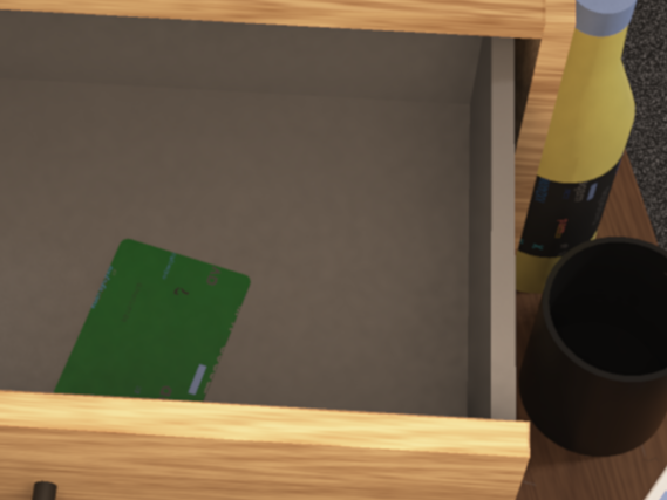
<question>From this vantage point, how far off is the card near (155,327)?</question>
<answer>27.3 inches</answer>
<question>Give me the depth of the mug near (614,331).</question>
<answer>38.1 inches</answer>
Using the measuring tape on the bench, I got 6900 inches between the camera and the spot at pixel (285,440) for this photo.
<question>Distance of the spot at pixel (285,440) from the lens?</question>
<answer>I think there's been a mix-up: it looks like 22.4 inches, not 6900 inches.</answer>
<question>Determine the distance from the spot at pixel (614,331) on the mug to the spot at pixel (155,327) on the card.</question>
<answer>13.8 inches</answer>
